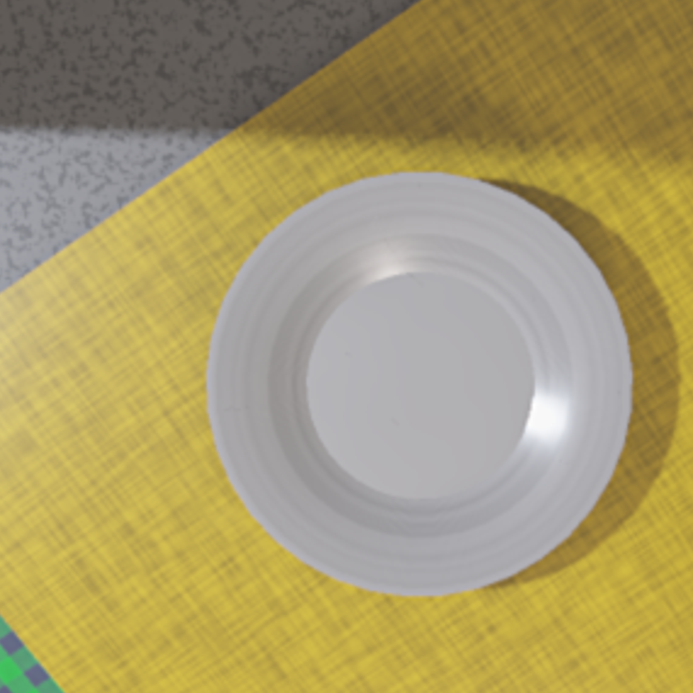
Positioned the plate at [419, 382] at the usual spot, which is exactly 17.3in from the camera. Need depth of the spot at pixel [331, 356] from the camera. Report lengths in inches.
17.3

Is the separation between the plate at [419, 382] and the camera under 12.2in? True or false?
false

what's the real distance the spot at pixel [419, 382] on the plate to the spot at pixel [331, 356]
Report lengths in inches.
1.6

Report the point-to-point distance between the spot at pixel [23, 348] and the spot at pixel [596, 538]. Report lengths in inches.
10.4

